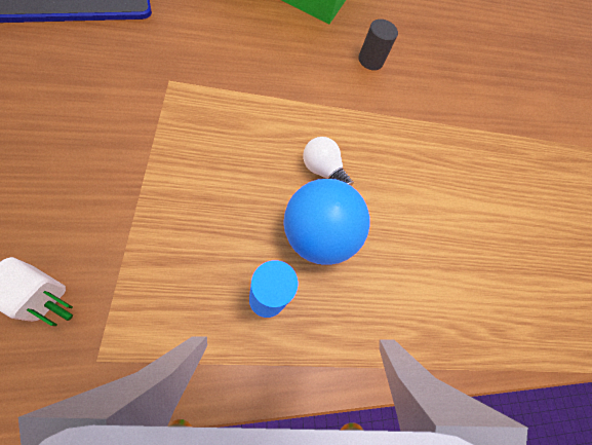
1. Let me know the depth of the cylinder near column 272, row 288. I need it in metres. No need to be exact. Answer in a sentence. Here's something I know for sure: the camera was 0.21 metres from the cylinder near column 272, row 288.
The depth of the cylinder near column 272, row 288 is 0.21 metres.
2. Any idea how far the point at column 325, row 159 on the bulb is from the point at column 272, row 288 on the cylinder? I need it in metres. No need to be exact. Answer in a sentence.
The segment joining the point at column 325, row 159 on the bulb and the point at column 272, row 288 on the cylinder has a length of 0.13 metres.
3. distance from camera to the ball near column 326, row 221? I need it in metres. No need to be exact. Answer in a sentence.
The depth of the ball near column 326, row 221 is 0.23 metres.
